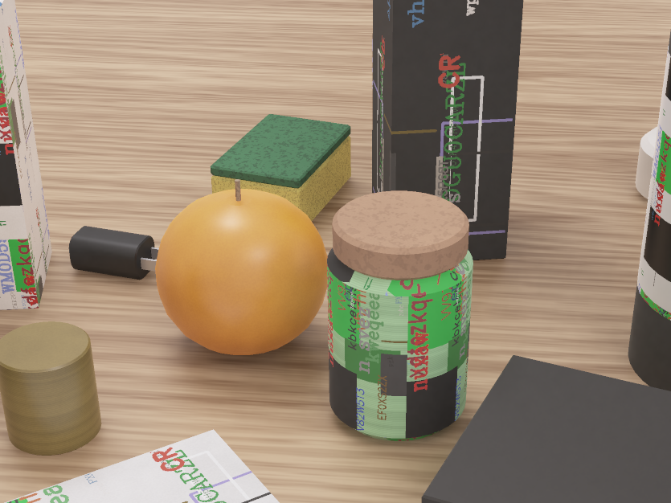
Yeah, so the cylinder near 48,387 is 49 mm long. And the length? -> 49 mm
